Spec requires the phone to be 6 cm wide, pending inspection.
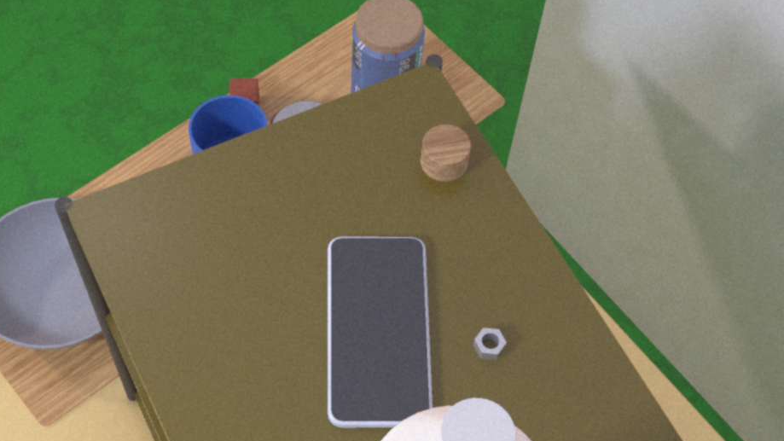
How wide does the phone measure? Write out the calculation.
Distance ~ 83.8 cm
Endpoints: (328, 332), (428, 332)
Size in the image = 428 - 328 = 100 px
Focal length ~ 1200 px
True size = distance * size in the image / focal length = 83.8 * 100 / 1200 = 7.0 cm
